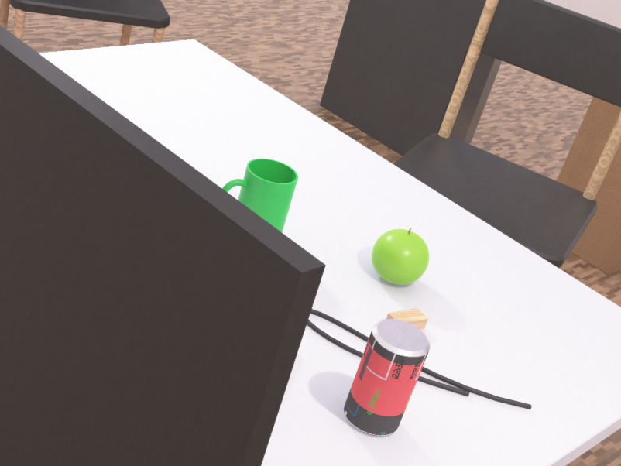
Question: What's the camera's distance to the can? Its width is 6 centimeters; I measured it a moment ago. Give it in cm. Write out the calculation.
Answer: True size ≈ 6.0 cm, as given
Endpoints: (358, 366), (413, 388)
Size in the image = √((413 − 358)² + (388 − 366)²) = 59 px
Focal length ≈ 1020 px
Distance from the camera = focal length × true size / size in the image = 1020 × 6.0 / 59 = 103.7 cm
